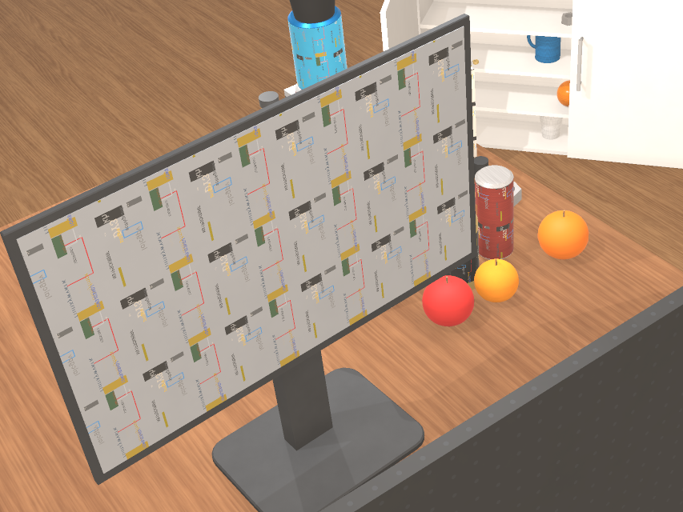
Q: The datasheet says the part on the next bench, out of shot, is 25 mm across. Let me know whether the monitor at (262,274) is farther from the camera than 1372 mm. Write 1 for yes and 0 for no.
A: 0
